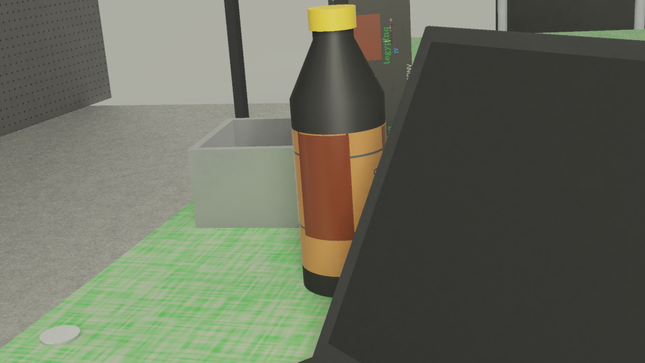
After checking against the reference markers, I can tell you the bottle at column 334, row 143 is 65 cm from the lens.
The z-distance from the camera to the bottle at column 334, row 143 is 65 cm.
